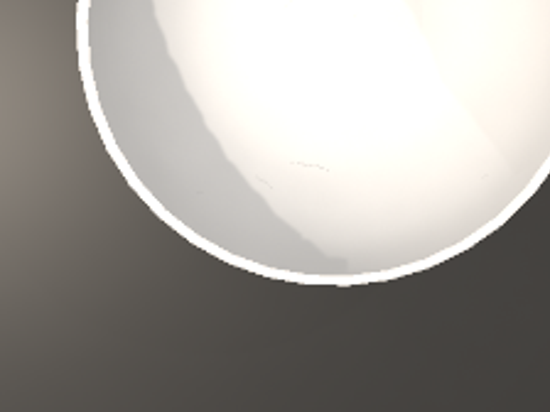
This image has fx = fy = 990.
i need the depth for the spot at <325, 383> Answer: 34.9 cm.
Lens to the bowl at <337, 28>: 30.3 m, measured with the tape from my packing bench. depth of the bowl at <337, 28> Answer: That 30.3 m doesn't fit this picture. I'd estimate 30.3 cm.
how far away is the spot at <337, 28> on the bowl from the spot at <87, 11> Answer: 7.8 cm.
